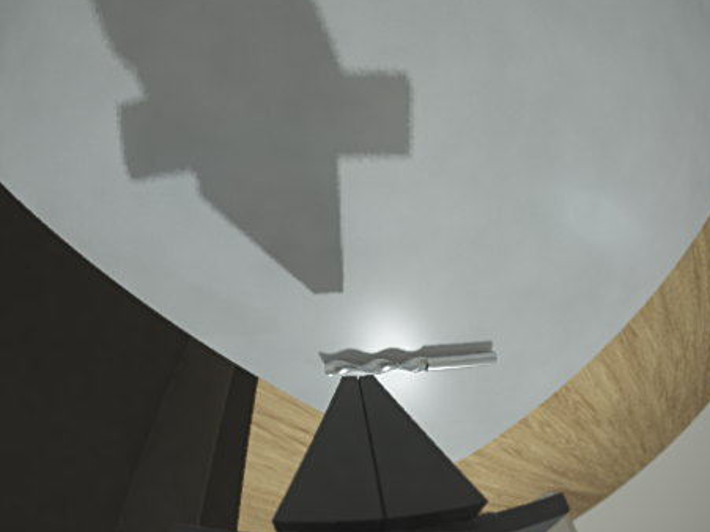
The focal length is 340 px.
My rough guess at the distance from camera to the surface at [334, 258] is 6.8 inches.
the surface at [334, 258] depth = 4.6 inches
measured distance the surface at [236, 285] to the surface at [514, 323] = 4.7 inches
